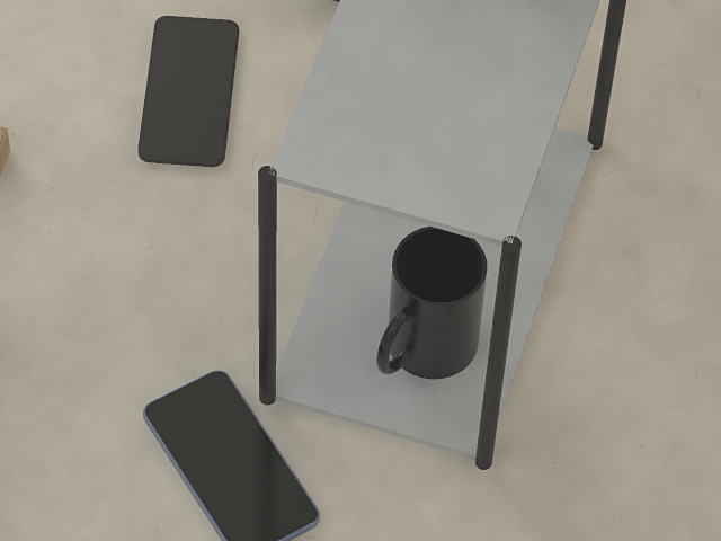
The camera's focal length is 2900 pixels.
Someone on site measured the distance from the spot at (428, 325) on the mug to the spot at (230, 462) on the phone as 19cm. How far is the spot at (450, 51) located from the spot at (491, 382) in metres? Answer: 0.25 m.
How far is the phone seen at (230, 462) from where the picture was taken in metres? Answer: 2.28 m.
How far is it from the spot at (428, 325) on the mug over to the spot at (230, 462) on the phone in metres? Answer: 0.19 m.
